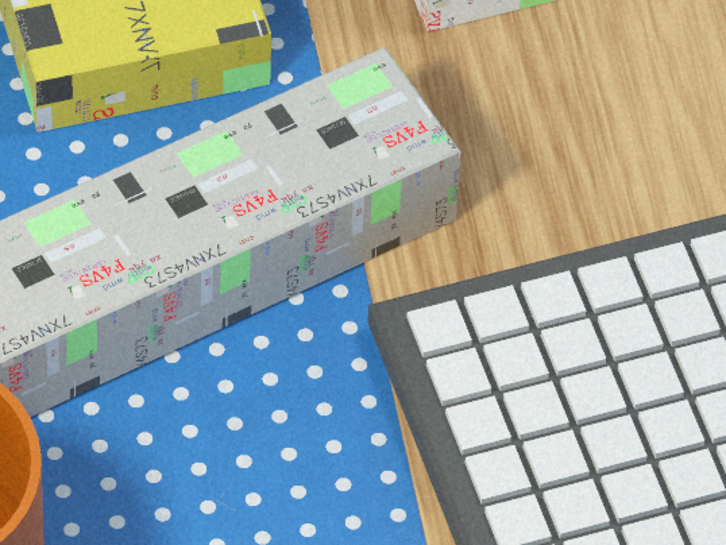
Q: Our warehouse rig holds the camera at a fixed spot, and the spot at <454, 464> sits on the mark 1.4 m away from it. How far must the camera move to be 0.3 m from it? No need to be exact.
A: 1.1 m
